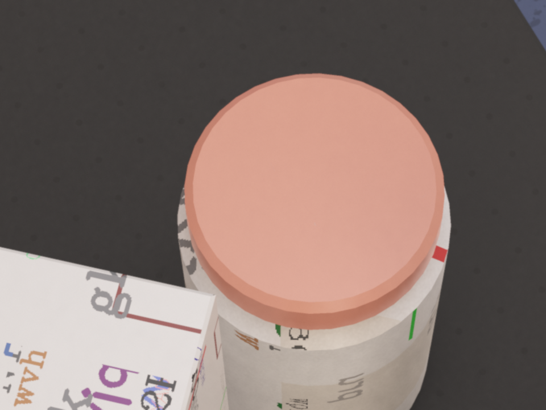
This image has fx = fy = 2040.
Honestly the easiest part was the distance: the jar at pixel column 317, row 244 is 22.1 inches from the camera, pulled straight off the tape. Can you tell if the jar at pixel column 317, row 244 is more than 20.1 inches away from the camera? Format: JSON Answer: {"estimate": true}
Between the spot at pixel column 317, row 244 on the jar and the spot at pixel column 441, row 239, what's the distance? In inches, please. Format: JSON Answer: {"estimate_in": 1.7}
